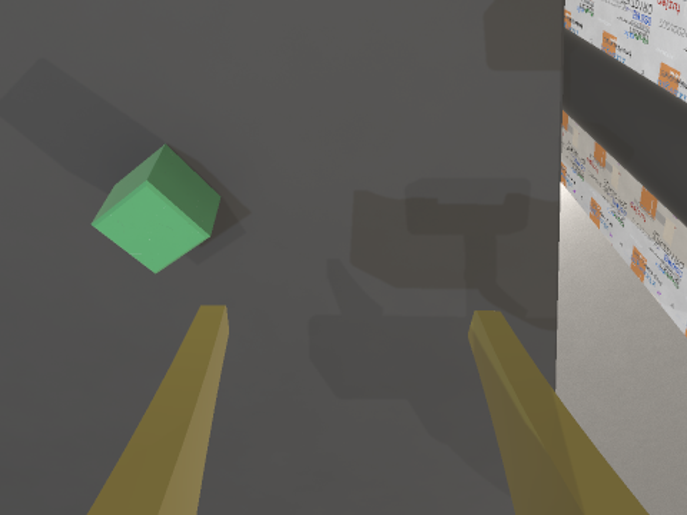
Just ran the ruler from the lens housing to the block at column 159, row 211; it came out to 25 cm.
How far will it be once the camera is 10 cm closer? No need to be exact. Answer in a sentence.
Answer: That comes to 15 cm.
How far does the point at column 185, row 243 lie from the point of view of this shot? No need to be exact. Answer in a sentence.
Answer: That's 26 cm.
